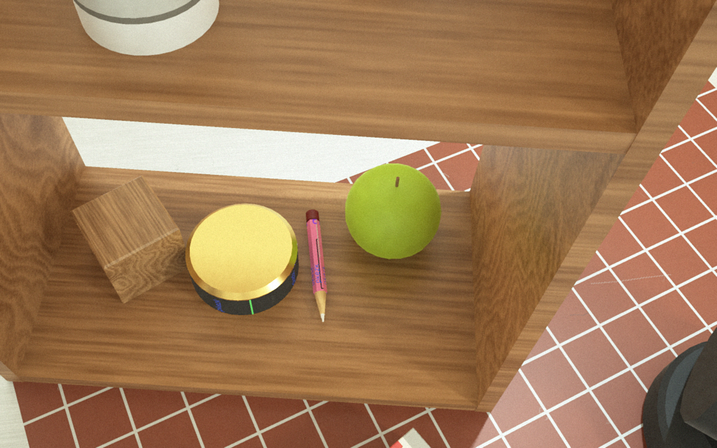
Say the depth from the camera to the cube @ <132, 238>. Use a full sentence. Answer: The cube @ <132, 238> has a depth from the camera of 50.7 cm.
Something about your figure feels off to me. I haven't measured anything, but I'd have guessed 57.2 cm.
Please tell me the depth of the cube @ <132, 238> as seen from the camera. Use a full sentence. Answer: The camera depth at the cube @ <132, 238> is 50.7 cm.
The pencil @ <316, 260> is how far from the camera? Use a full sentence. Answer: The camera is separated from the pencil @ <316, 260> by 55.9 cm.
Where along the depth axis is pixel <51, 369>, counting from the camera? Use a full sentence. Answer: Seen from the camera, pixel <51, 369> lies at a depth of 51.4 cm.
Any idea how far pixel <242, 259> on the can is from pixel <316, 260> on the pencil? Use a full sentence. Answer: A string stretched from pixel <242, 259> on the can to pixel <316, 260> on the pencil would measure 6.2 cm.
